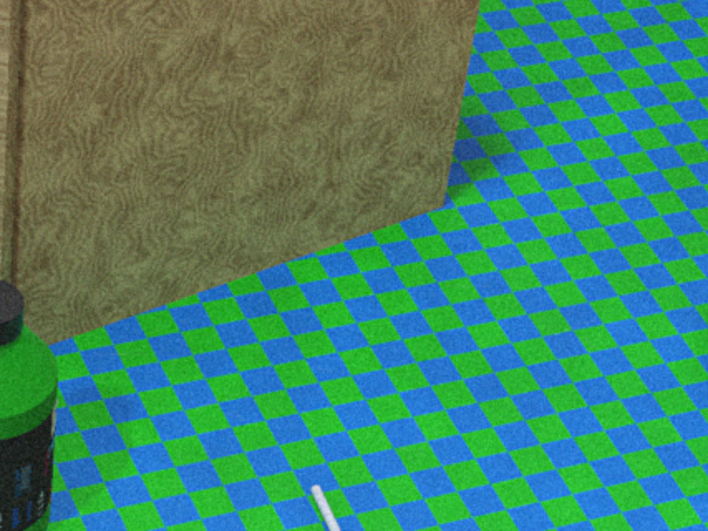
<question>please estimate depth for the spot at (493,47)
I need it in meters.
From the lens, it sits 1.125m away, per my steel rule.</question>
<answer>1.125</answer>
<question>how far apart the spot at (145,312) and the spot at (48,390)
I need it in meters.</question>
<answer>0.136</answer>
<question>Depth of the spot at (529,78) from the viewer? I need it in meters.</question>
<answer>1.111</answer>
